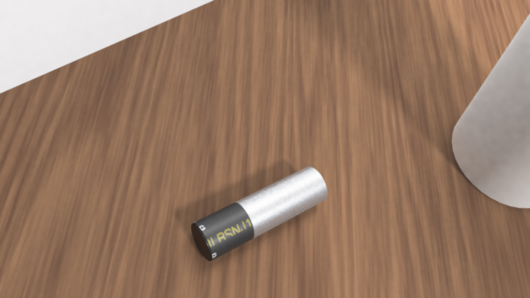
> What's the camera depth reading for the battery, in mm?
183
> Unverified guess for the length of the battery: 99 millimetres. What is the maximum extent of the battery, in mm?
51
